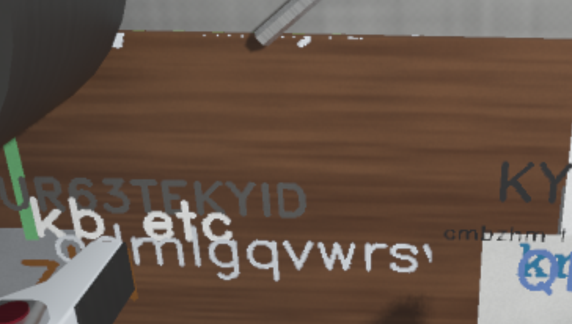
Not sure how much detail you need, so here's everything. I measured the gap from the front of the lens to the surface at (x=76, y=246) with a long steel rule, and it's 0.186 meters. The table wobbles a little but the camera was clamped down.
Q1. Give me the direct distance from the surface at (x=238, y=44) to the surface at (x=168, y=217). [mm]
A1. approx. 50 millimetres

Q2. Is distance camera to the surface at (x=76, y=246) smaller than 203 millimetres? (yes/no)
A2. yes

